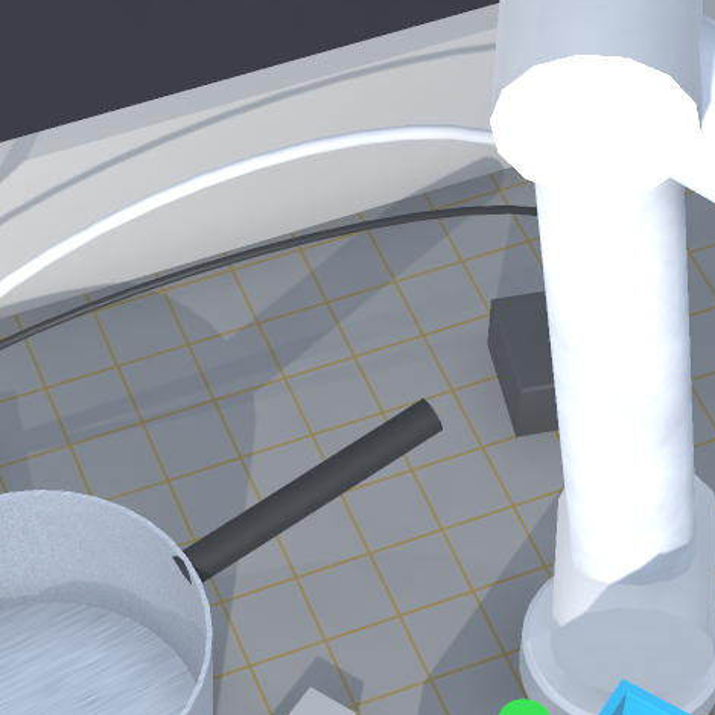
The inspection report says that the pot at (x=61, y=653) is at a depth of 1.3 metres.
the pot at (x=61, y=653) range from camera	1.3 metres.
